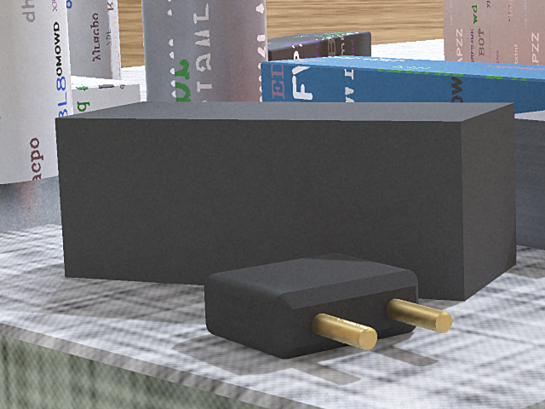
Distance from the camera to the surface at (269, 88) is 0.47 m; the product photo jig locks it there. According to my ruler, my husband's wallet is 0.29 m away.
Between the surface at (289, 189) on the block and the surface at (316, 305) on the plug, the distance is 0.052 m.
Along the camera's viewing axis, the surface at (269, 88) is 0.47 m out.
